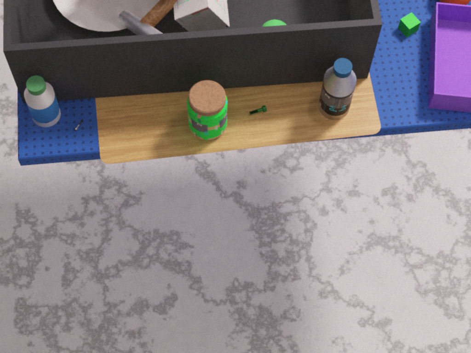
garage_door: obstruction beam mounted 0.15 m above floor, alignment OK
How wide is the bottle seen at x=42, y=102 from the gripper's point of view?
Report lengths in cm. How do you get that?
Distance from the camera ≈ 157.9 cm
Edge pixels: (27, 105), (55, 96)
Apparent span = √((55 - 27)² + (105 - 96)²) = 29 px
Focal length ≈ 960 px
True span = distance from the camera · apparent span / focal length = 157.9 · 29 / 960 = 4.8 cm
